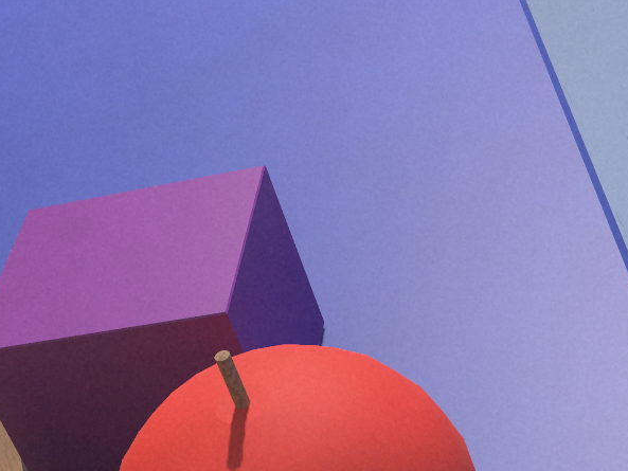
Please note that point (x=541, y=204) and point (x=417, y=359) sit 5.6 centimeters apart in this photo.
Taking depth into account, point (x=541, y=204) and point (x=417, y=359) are 5.6 centimeters apart.
